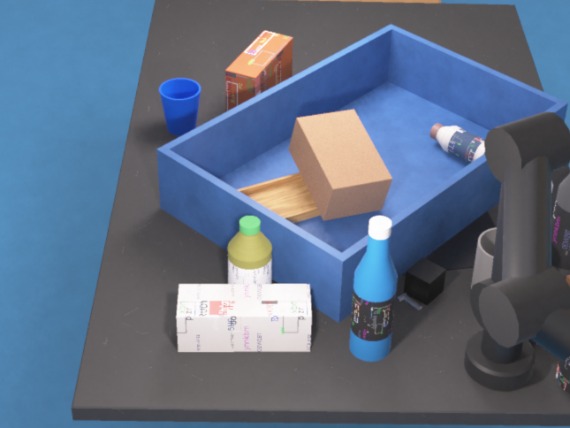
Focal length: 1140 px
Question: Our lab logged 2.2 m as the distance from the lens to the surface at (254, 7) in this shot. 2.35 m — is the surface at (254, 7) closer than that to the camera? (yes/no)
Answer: Yes.

